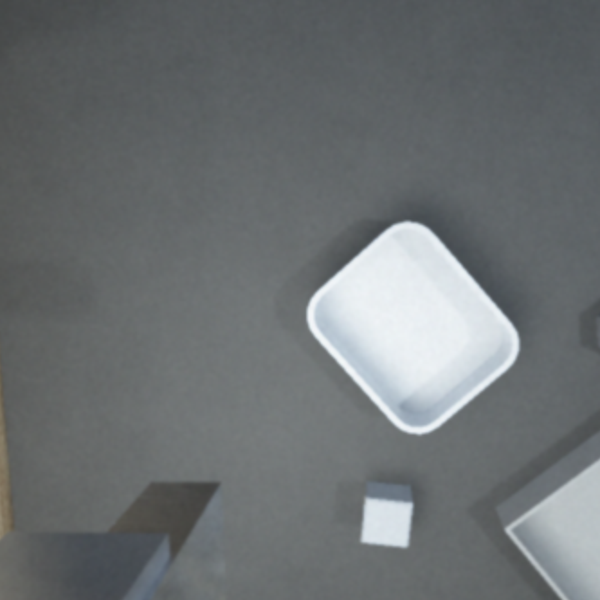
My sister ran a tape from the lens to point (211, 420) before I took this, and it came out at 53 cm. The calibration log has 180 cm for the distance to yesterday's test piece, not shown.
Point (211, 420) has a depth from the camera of 53 cm.
